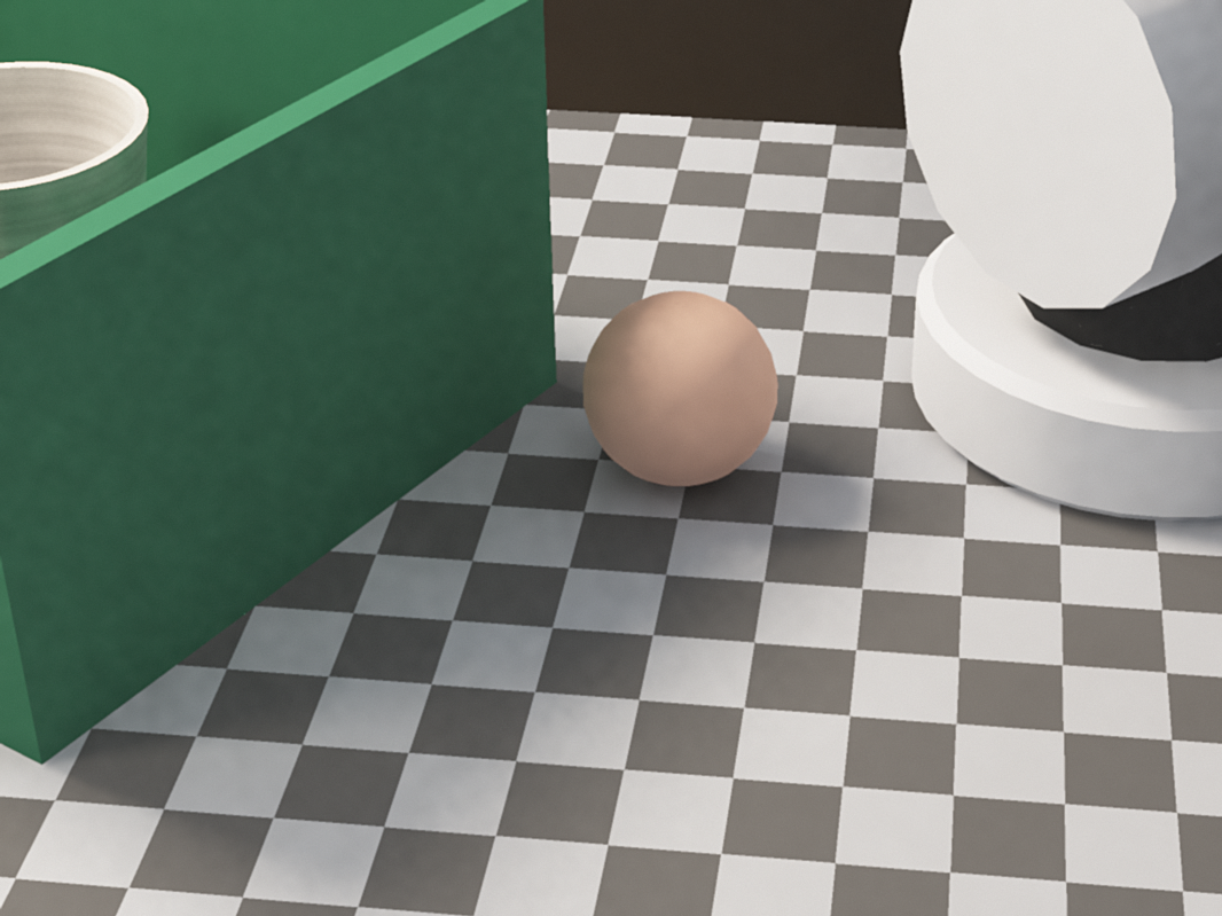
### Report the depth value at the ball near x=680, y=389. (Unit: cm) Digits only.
61

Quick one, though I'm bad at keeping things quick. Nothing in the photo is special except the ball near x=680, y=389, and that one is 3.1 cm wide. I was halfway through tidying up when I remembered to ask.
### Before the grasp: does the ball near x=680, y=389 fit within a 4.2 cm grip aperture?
yes

